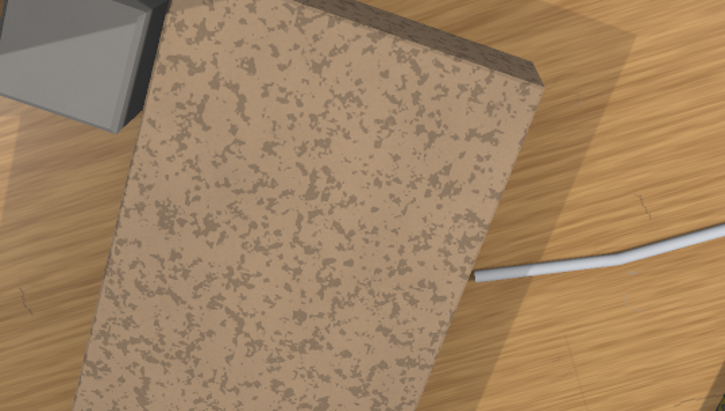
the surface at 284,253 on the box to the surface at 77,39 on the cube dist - 77mm
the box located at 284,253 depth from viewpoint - 255mm
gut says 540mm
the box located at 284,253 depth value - 255mm
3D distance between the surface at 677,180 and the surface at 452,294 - 81mm
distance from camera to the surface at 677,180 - 272mm
